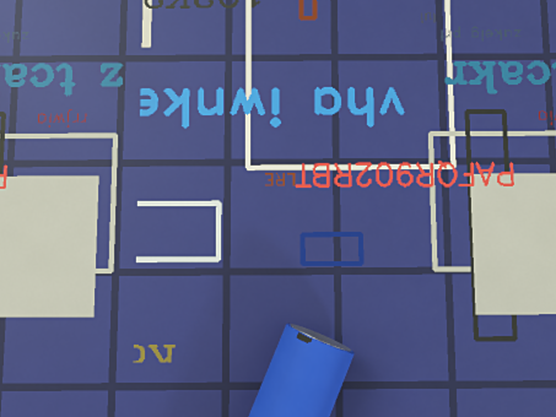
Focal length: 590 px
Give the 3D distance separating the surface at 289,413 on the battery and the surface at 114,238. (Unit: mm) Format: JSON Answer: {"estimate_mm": 75}
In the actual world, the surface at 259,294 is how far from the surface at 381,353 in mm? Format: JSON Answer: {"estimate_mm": 41}
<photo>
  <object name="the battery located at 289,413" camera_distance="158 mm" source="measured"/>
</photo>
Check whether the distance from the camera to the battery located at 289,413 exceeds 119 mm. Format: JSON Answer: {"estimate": true}
